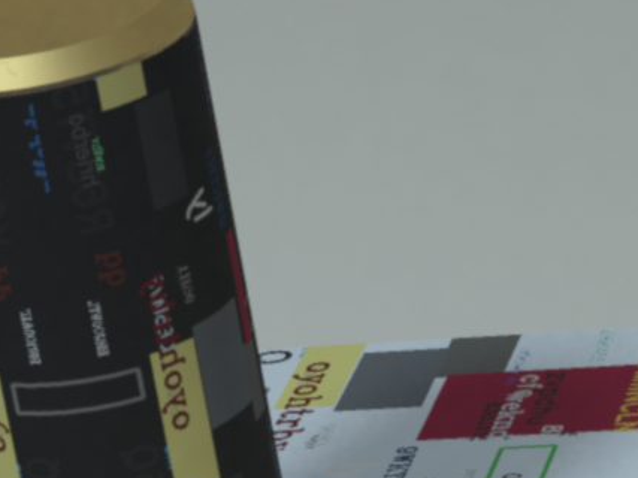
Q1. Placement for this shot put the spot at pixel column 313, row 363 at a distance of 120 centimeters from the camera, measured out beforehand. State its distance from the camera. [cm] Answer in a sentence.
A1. It's 120 centimeters.

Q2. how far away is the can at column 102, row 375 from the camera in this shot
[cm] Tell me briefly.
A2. 97.5 centimeters from the camera.

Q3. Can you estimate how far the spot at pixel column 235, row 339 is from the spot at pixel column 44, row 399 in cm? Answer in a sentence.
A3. It comes to 4.5 centimeters.

